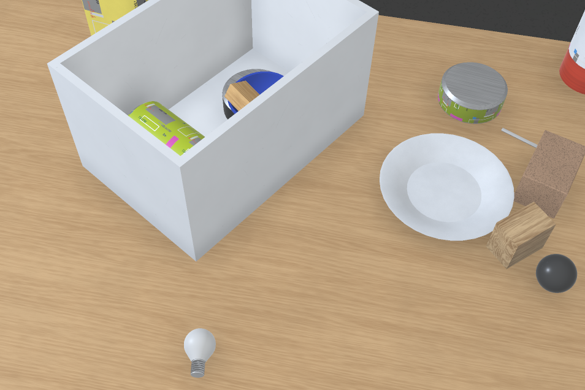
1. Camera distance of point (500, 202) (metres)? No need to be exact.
0.84
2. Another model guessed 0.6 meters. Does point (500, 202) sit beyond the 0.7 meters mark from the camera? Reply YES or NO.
YES
